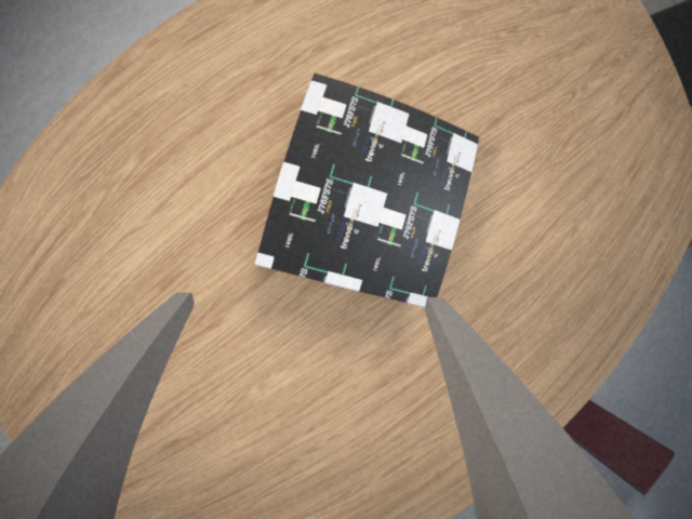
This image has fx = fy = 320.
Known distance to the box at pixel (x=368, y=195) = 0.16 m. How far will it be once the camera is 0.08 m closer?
0.08 m
